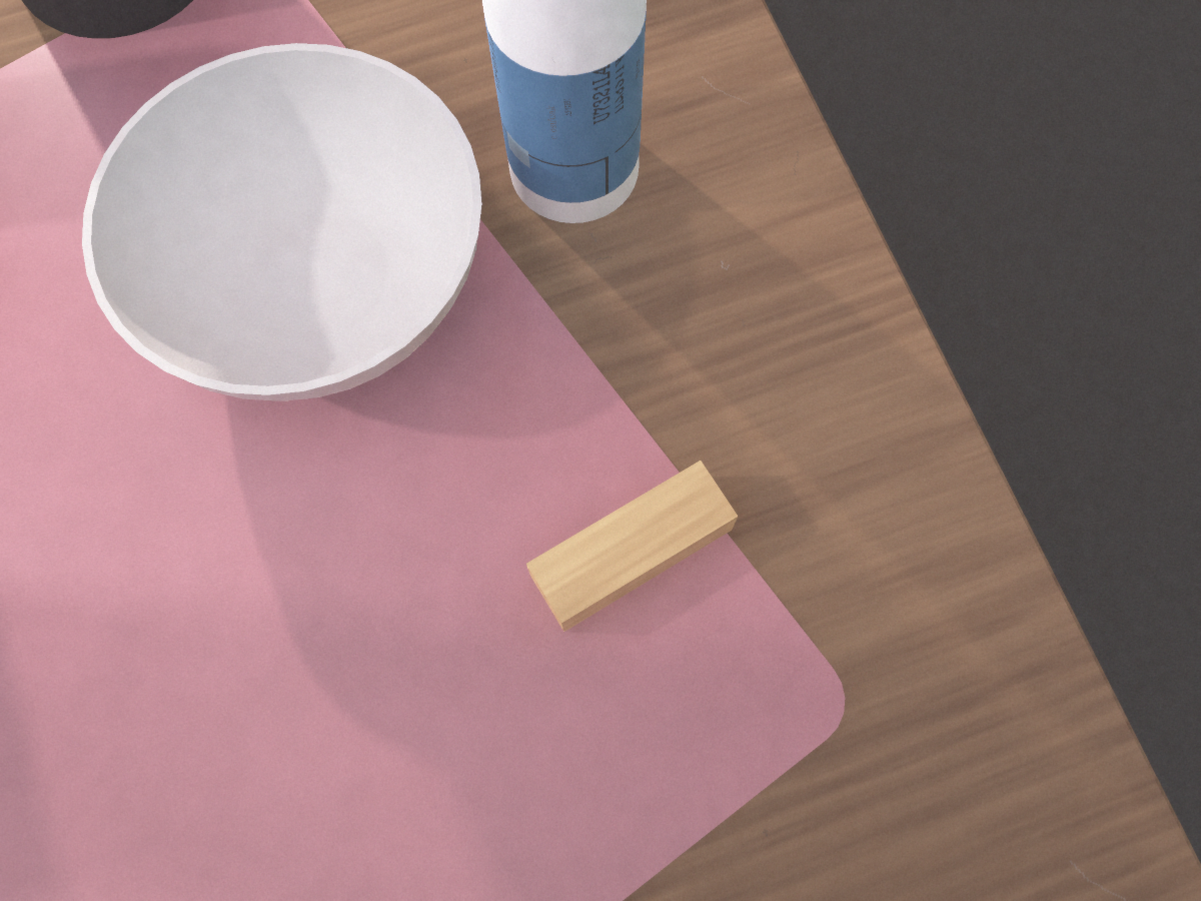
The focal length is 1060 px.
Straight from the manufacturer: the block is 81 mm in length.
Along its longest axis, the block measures 81 mm.
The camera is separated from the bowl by 478 mm.
